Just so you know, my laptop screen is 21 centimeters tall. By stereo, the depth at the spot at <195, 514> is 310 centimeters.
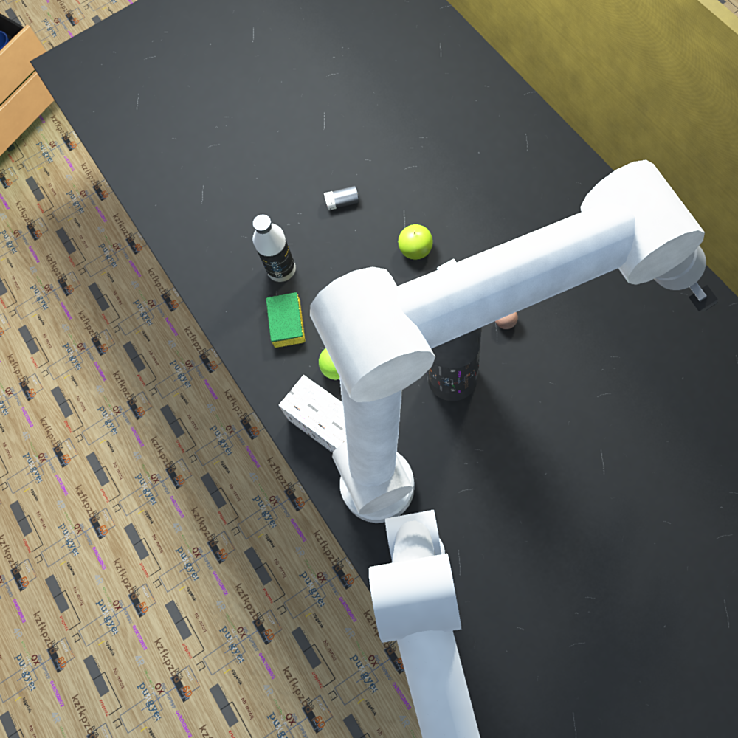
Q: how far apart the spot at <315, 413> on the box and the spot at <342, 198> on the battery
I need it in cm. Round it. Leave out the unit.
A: 63
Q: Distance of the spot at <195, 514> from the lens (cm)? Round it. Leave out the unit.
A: 310
